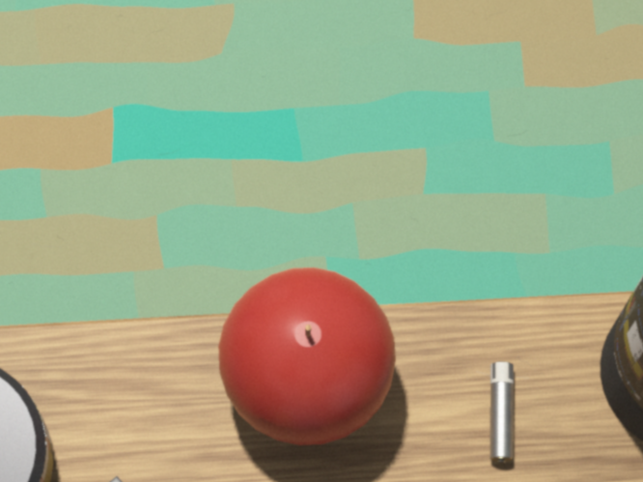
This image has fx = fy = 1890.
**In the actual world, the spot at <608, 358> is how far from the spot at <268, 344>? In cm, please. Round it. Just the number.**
16

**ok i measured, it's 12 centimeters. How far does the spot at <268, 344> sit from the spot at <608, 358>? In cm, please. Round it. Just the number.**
12

